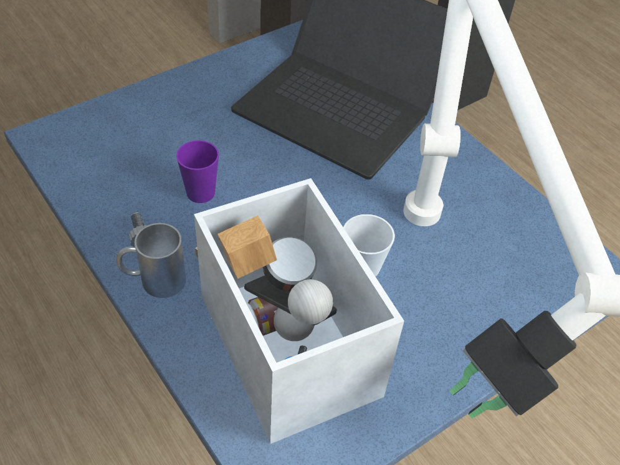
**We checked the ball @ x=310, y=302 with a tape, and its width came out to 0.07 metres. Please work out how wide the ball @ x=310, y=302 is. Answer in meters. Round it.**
0.07 metres

